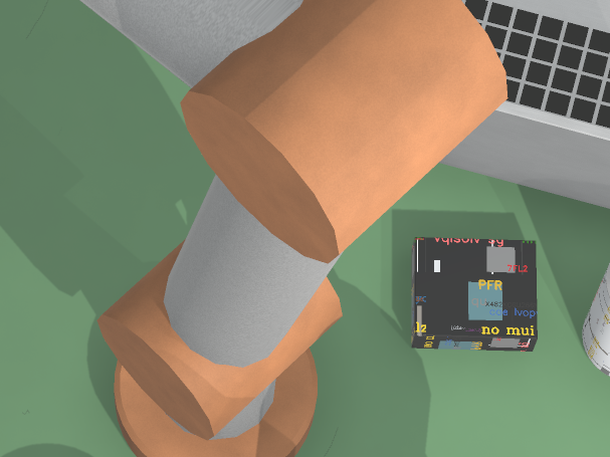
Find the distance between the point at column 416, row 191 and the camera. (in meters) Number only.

2.01

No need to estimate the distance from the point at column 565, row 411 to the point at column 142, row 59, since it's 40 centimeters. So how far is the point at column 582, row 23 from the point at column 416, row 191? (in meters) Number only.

0.18

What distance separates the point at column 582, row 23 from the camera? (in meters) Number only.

2.06

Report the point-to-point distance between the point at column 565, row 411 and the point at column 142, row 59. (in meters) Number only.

0.4

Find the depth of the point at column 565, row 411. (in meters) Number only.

1.96

